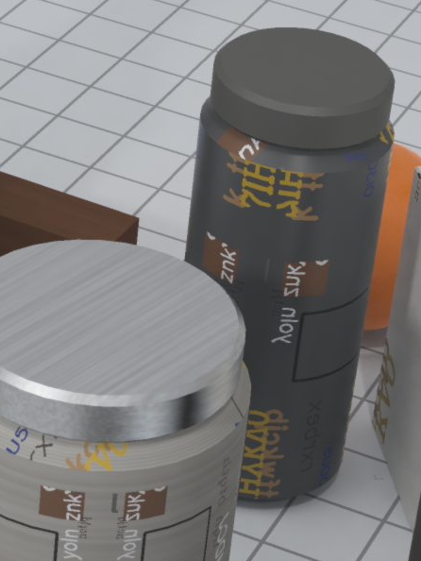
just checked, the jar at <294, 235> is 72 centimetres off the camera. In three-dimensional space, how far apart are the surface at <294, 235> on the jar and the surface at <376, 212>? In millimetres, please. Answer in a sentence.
Going straight from the surface at <294, 235> on the jar to the surface at <376, 212> covers 31 millimetres.
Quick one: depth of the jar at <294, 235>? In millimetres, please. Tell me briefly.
The depth at the jar at <294, 235> is 720 millimetres.
